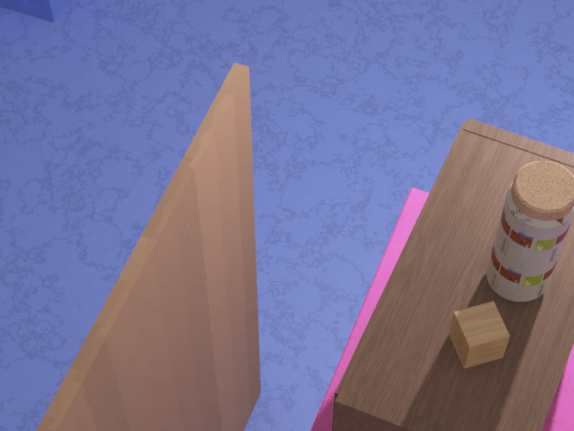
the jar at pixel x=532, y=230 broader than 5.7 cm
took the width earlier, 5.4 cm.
nope
